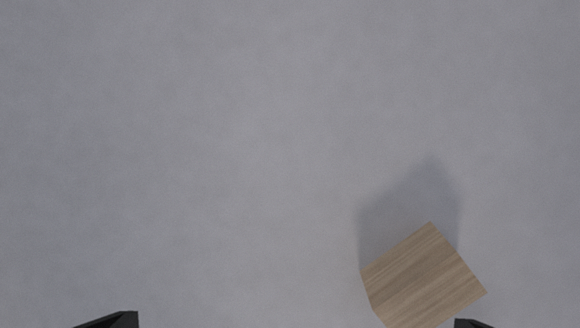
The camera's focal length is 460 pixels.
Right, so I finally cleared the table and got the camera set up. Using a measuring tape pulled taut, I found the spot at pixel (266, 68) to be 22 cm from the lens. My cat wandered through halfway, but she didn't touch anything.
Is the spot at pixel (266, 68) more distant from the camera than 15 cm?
yes
